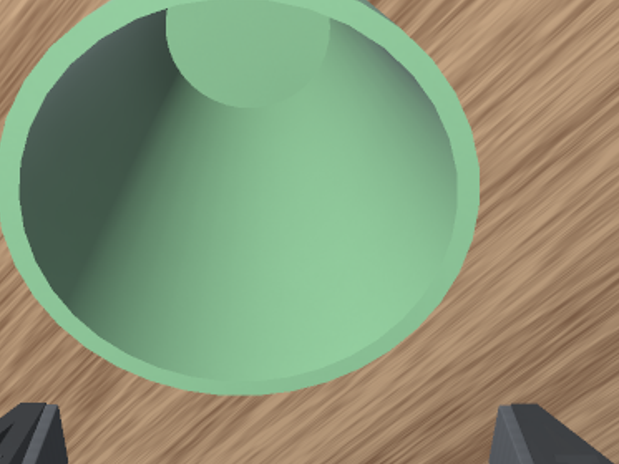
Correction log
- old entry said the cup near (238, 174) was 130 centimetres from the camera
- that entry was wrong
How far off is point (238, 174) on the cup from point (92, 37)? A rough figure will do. Just about 8 centimetres.
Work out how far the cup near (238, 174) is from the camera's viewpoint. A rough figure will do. It's roughly 16 centimetres from the lens.
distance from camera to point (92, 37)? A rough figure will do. Depth: 9 centimetres.
